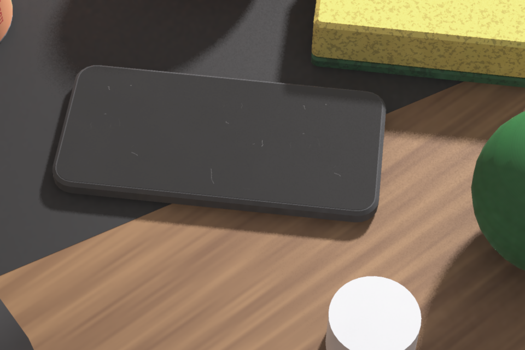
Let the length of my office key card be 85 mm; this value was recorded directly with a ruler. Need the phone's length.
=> 144 mm
